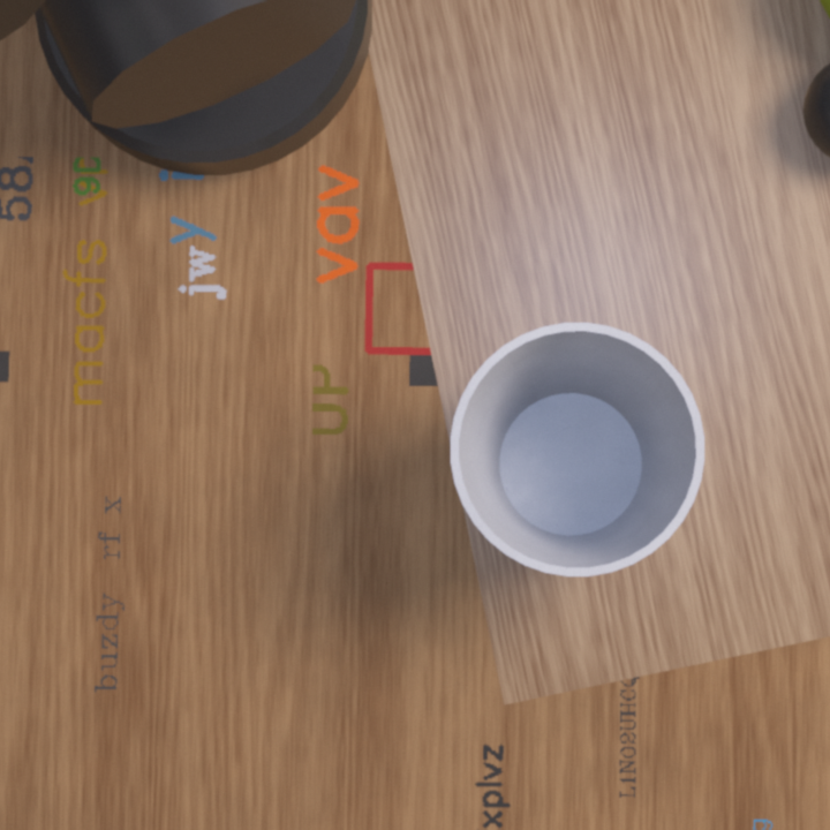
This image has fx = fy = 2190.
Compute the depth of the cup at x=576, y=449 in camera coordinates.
Approx. 34.8 inches
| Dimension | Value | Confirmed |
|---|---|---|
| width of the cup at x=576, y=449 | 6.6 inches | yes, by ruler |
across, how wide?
6.6 inches
